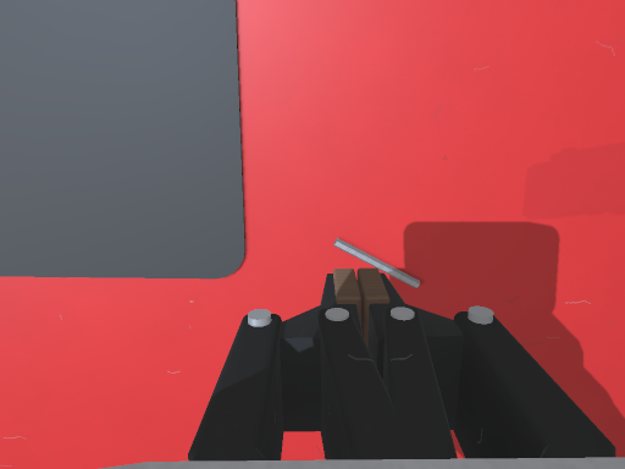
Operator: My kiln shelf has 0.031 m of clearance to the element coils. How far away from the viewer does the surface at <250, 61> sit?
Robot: approximately 0.18 m
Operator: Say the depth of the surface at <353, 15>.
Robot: approximately 0.174 m
